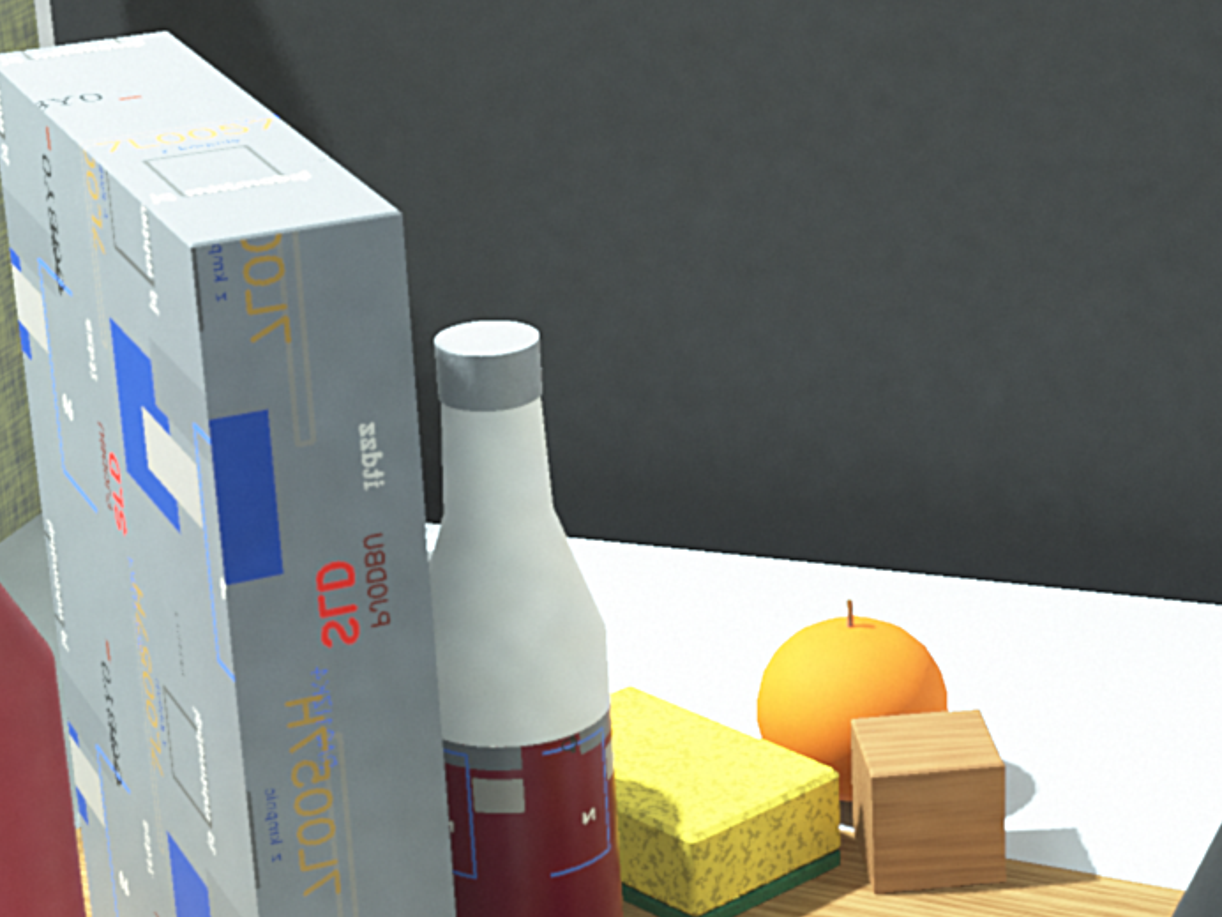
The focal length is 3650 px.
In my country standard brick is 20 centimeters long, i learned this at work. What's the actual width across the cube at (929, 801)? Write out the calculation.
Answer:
Distance ≈ 121.8 cm
Endpoints: (853, 807), (1003, 795)
Size in pixels = √((1003 - 853)² + (807 - 795)²) = 150 px
Real size = distance × size in pixels / focal length = 121.8 × 150 / 3650 = 5.0 cm
